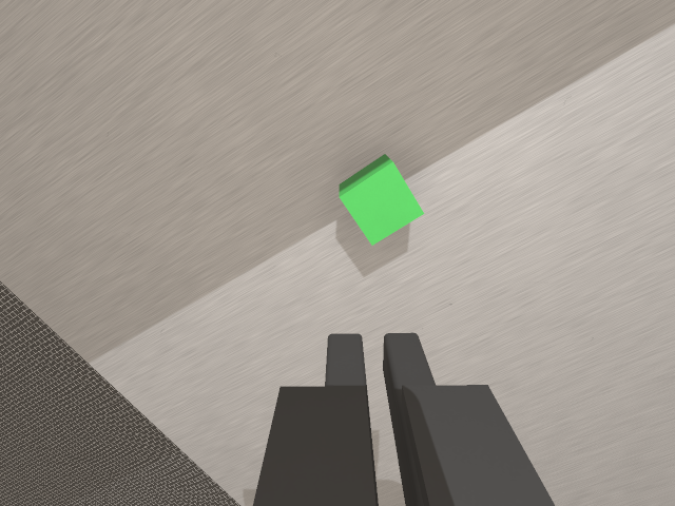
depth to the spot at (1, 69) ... 195 mm
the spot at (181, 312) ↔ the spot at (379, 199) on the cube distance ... 162 mm
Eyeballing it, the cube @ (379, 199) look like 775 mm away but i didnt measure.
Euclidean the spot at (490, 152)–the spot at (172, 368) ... 267 mm
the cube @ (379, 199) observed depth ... 189 mm
